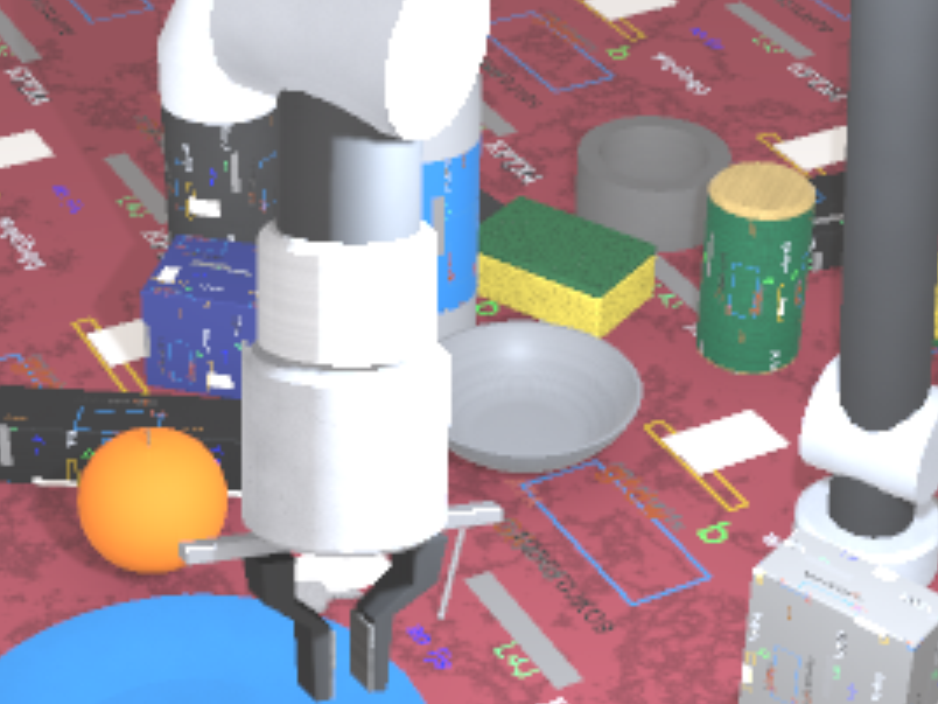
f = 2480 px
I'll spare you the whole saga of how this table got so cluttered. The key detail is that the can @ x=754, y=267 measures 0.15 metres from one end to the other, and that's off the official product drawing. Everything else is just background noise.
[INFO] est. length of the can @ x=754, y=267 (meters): 0.15
